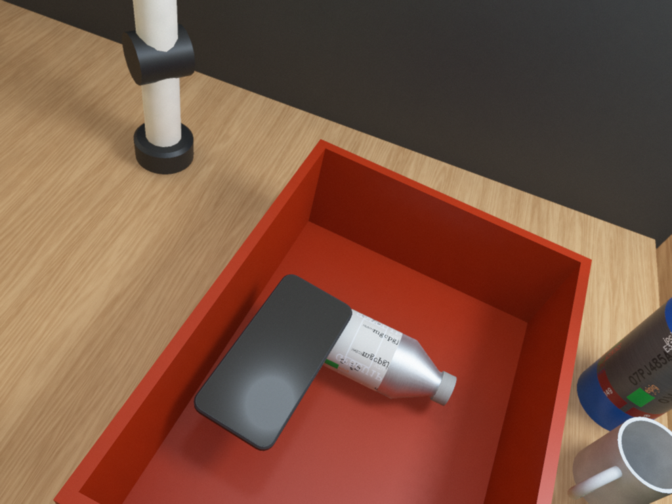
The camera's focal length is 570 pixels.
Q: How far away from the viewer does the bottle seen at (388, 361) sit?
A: Roughly 52.1 cm from the viewpoint.
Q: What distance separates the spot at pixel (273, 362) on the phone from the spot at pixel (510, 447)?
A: The distance is about 22.7 cm.
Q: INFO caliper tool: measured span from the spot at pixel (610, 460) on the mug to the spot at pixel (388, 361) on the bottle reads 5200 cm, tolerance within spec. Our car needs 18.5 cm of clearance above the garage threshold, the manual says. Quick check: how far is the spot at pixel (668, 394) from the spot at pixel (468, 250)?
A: Somewhere around 22.7 cm.
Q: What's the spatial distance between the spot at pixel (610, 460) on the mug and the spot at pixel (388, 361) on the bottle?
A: I think there's been a mix-up: it looks like 21.1 cm, not 5200 cm.
